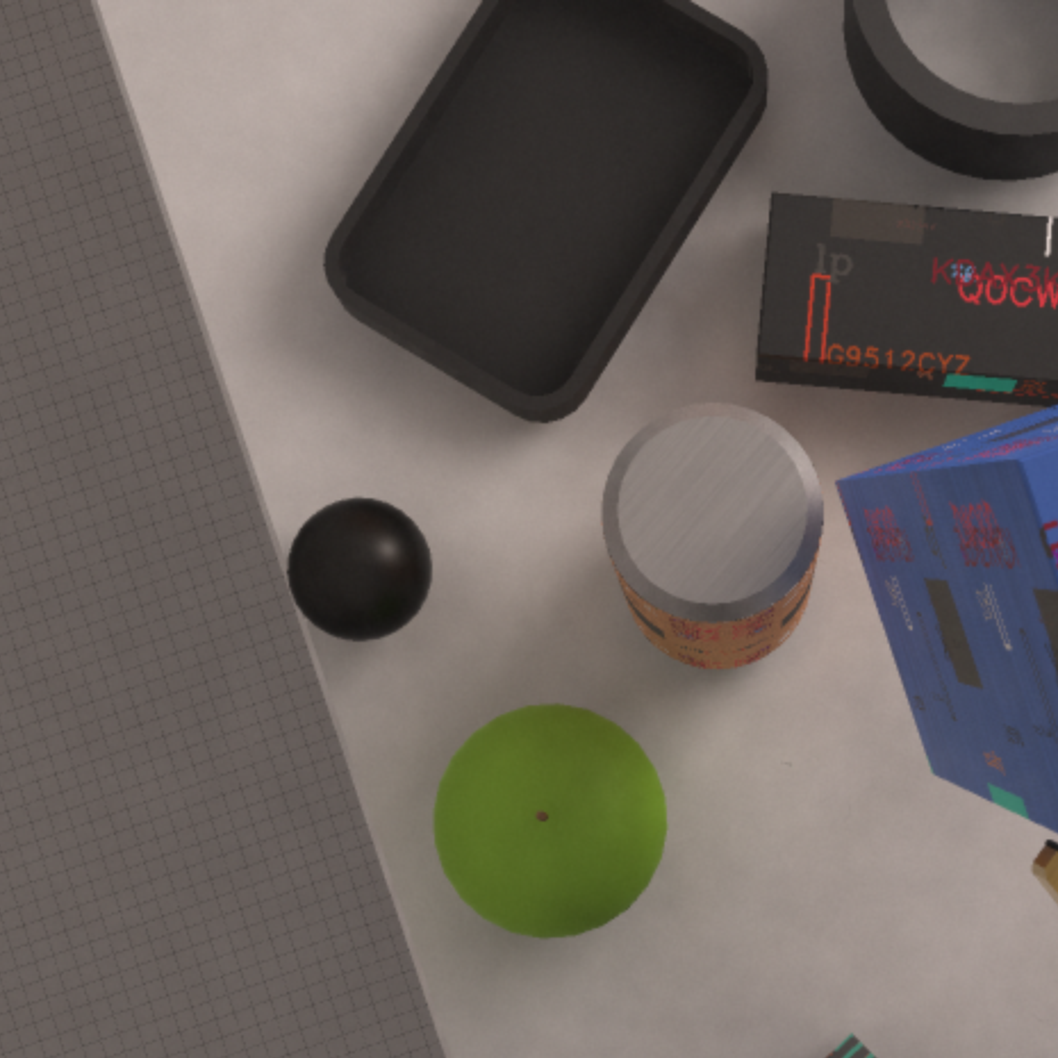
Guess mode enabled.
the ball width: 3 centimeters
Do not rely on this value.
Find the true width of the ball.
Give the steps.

Depth: about 77.4 cm
Endpoints: (287, 569), (431, 569)
Span in pixels = 431 - 287 = 144 px
Focal length: about 2840 px
Real span = depth * span in pixels / focal length = 77.4 * 144 / 2840 = 3.9 cm
